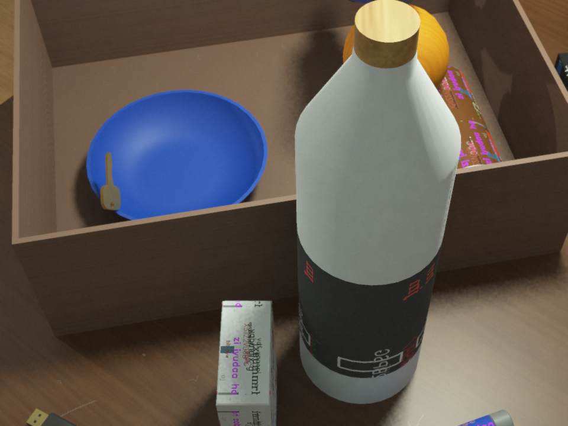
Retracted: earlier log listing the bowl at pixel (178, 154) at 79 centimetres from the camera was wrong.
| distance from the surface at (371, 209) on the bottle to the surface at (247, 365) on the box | 15 centimetres. |
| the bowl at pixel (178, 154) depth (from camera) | 76 centimetres. |
